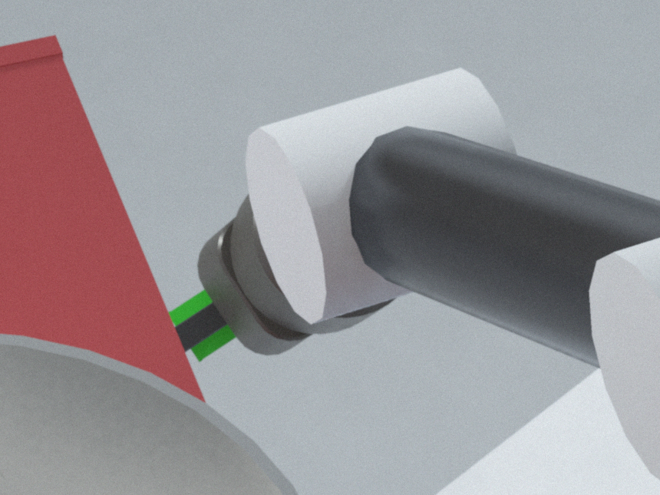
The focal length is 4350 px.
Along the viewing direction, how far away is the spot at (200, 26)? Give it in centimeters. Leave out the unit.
323.3
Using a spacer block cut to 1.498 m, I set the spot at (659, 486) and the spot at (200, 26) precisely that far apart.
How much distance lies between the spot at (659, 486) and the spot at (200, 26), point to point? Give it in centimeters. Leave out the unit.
149.8
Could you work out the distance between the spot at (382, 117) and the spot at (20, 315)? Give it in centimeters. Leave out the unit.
47.6
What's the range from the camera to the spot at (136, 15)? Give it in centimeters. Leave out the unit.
349.1
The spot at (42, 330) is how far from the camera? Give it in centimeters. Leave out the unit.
113.7
